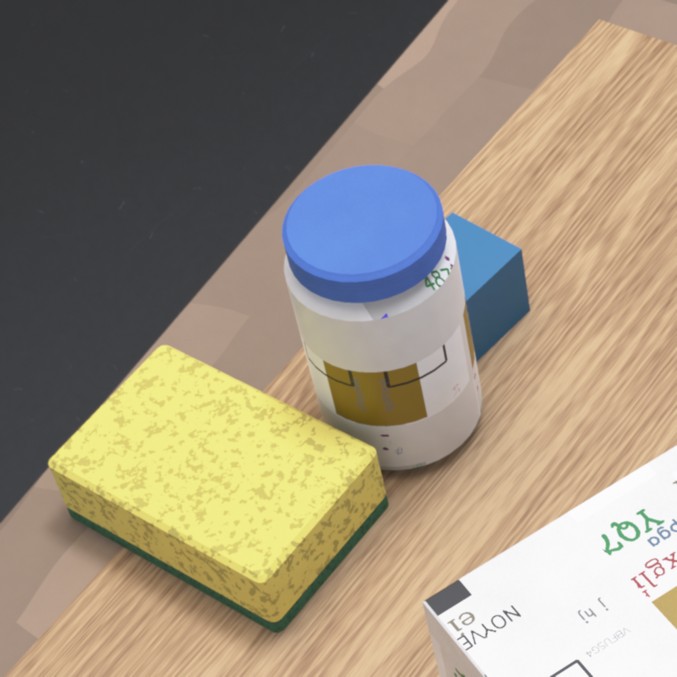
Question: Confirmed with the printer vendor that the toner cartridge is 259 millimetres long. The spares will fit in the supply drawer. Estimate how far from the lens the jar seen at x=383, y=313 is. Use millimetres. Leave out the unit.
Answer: 748

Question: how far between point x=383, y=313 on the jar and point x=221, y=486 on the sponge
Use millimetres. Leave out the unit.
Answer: 95

